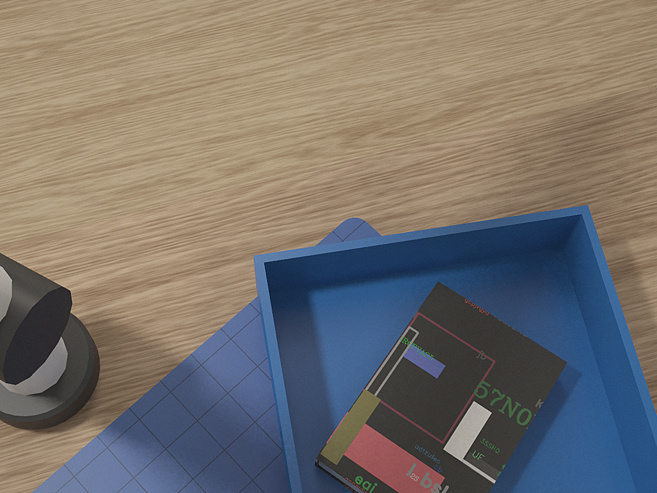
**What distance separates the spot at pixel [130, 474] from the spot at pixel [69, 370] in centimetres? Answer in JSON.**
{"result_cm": 10.2}

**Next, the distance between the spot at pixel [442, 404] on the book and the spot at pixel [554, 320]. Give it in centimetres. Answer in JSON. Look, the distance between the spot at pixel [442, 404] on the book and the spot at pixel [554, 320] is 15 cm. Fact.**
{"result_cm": 15}

